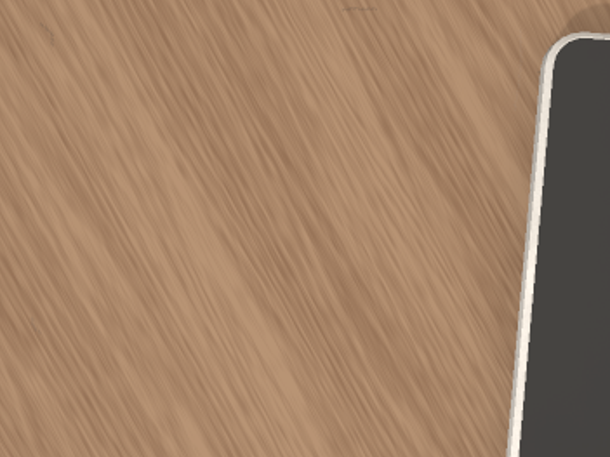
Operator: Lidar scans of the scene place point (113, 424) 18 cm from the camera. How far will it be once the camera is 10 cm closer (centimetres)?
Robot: 8 cm
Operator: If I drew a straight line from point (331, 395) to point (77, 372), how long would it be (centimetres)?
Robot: about 6 cm
